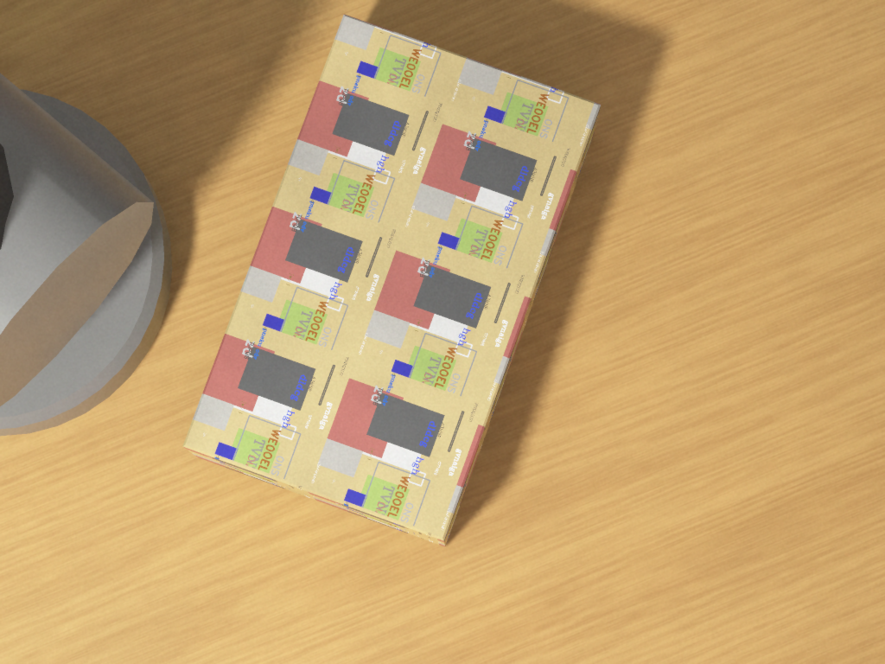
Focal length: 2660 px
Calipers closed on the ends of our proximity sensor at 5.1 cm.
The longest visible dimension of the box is 17.3 cm.
